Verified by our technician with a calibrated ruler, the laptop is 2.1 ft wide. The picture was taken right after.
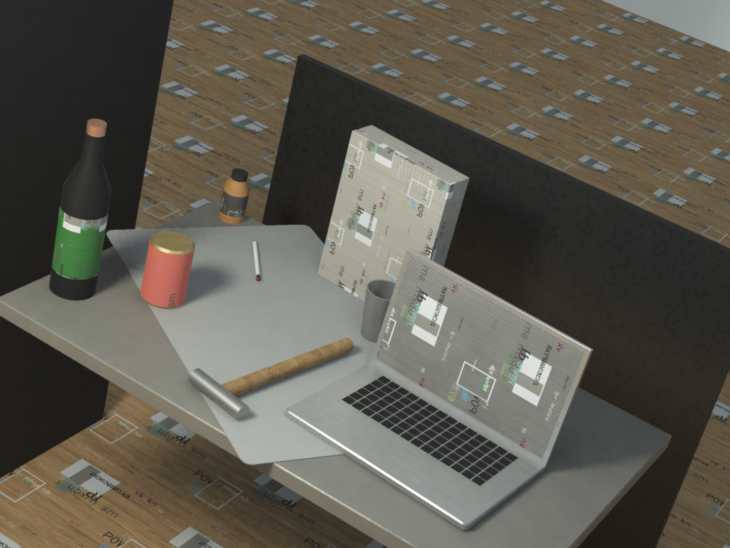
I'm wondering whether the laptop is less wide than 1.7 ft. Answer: Nope.
